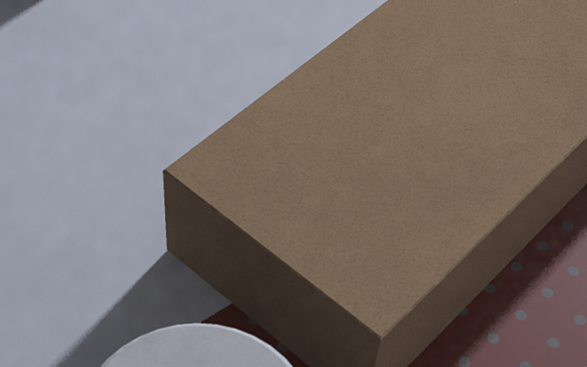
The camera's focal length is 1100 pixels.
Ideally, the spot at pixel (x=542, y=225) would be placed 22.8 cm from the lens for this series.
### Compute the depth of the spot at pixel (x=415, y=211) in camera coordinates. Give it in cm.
47.3

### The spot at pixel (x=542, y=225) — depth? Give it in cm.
54.4

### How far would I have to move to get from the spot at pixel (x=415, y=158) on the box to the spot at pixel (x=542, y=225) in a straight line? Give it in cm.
9.2

